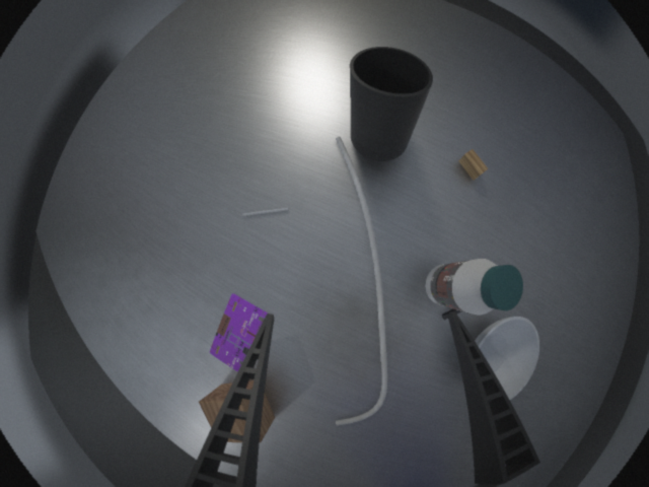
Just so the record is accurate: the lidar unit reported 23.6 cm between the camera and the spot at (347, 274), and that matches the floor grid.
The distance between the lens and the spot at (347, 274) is 23.6 cm.
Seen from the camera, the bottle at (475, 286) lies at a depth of 13.5 cm.
